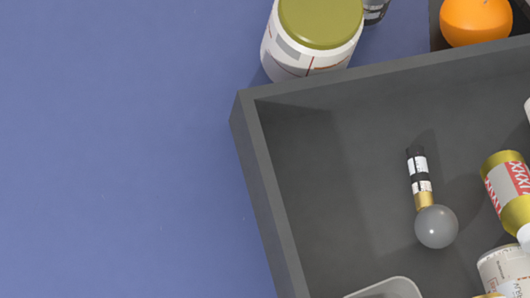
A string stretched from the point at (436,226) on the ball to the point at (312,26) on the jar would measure 0.23 m.
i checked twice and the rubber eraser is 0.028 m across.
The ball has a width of 0.04 m.
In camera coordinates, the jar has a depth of 1.61 m.
